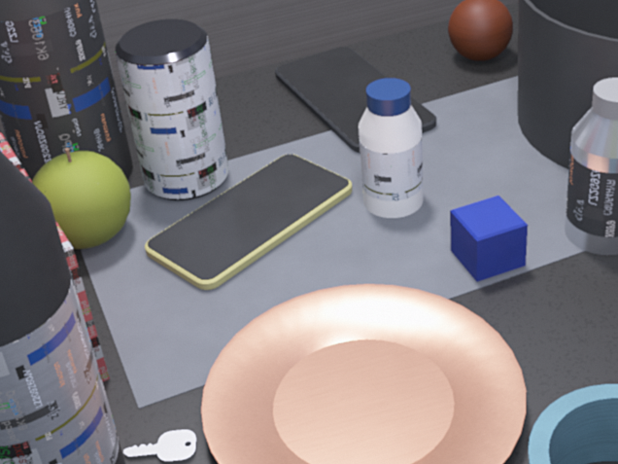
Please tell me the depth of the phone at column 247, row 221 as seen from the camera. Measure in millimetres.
Approximately 721 millimeters
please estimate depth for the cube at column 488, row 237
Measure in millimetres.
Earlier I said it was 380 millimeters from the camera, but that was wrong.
Approximately 640 millimeters
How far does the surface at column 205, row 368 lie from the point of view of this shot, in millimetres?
Approximately 620 millimeters
